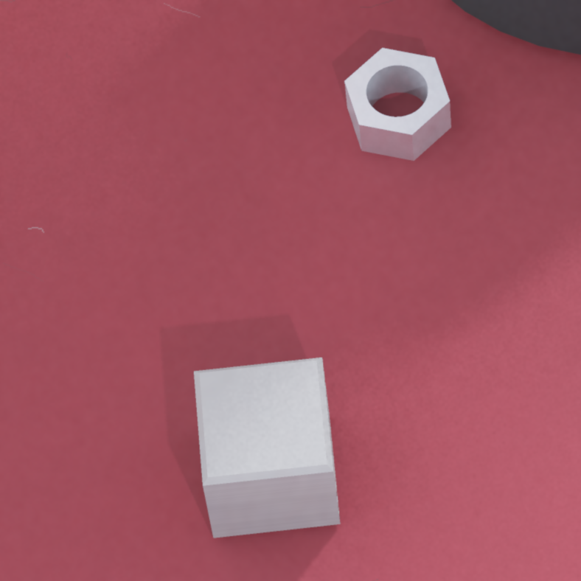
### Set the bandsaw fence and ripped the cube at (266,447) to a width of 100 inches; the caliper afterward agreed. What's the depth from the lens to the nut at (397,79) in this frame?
37 inches.

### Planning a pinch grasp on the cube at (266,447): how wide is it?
Roughly 1.3 inches. The 100 inches figure must have the wrong number or unit.

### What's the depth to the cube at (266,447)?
33.7 inches.

